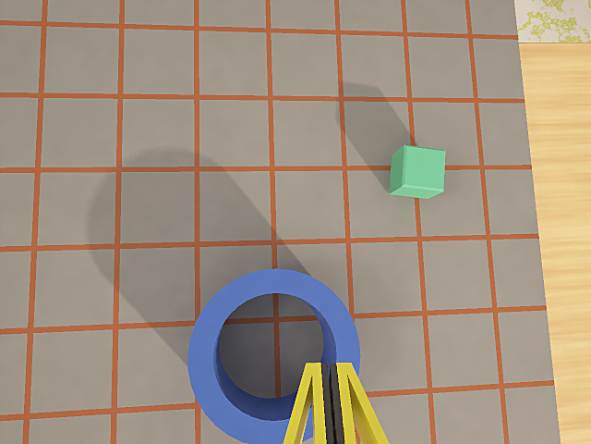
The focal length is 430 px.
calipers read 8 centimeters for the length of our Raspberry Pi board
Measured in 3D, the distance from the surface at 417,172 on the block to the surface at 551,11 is 153 centimeters.
